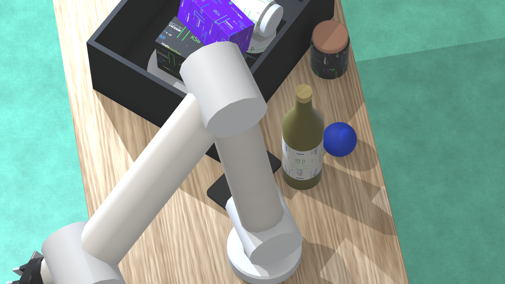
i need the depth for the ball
13.4 feet.
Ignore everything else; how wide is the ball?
0.2 feet.
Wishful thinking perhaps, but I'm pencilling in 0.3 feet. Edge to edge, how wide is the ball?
0.2 feet.
